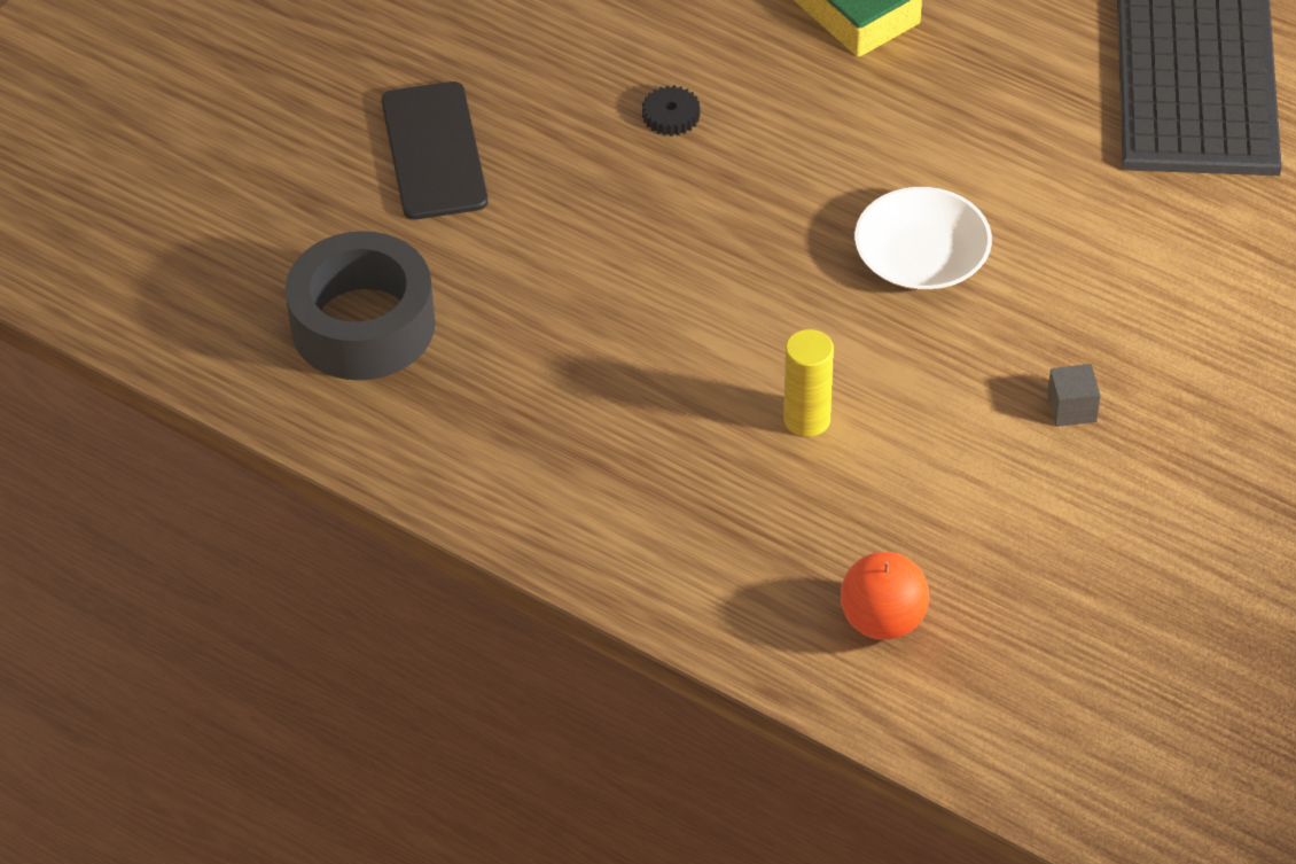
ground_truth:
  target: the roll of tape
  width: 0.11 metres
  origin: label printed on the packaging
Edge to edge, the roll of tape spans 0.11 metres.
